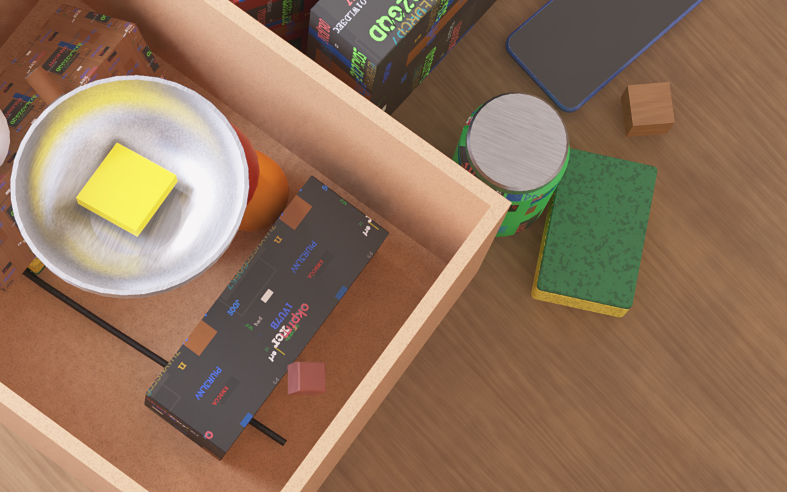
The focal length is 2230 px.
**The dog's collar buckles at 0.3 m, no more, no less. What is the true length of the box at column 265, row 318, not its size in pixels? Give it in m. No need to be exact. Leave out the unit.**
0.2

